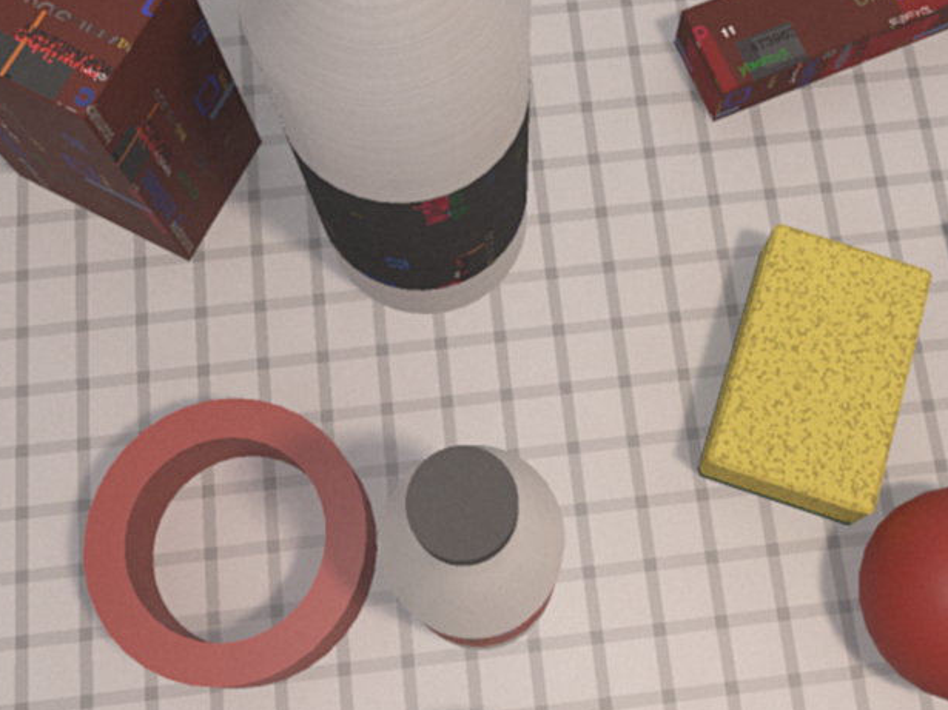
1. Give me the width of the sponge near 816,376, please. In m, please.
0.069 metres
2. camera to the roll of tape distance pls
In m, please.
0.588 metres
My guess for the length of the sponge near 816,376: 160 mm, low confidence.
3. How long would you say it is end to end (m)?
0.108 metres
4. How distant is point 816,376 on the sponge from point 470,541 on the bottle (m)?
0.246 metres
